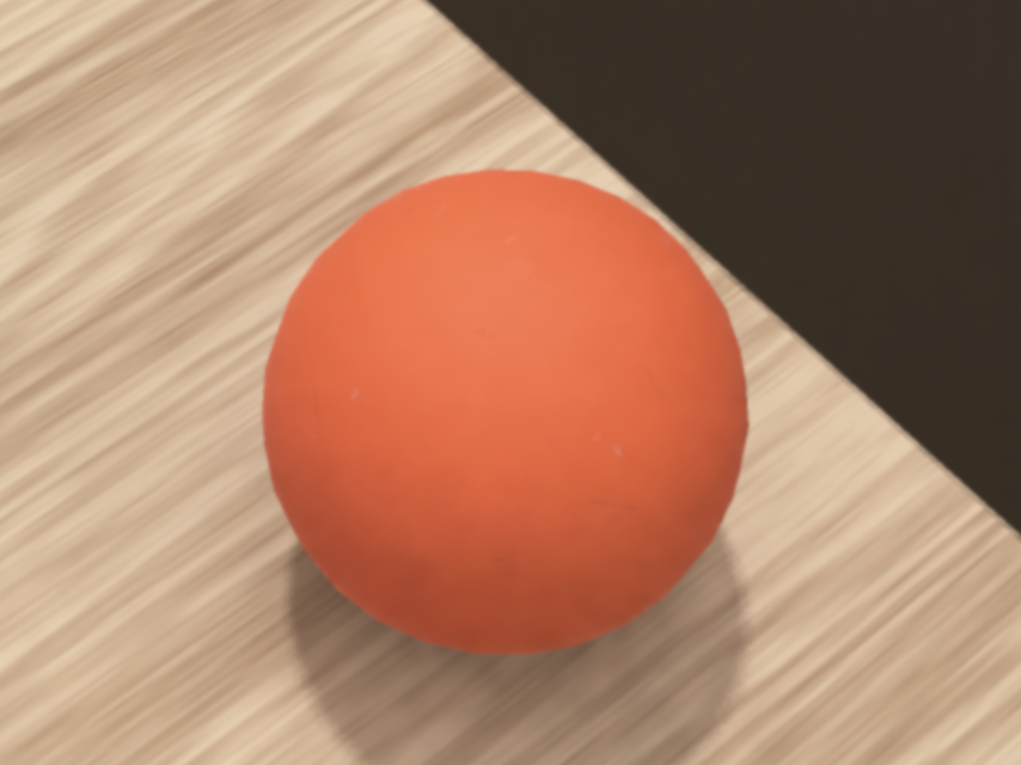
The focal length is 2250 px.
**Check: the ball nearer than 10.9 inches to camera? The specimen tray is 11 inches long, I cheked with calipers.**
Yes.

